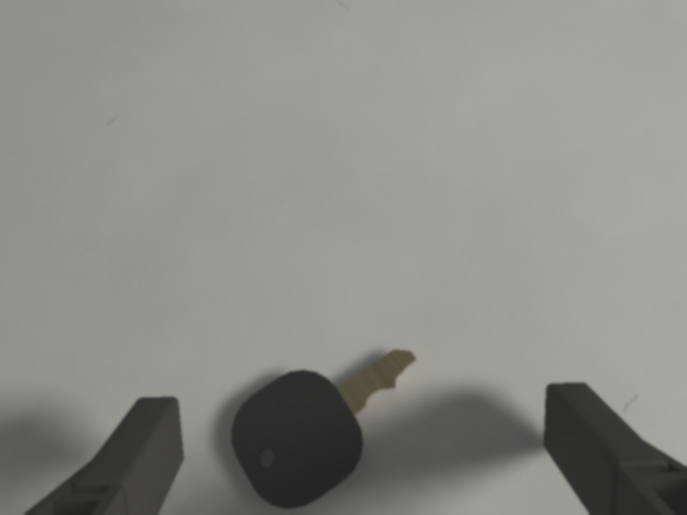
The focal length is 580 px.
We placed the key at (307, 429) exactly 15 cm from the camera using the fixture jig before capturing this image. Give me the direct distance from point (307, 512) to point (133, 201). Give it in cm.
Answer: 10.8 cm
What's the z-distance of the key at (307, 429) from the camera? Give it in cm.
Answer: 15 cm
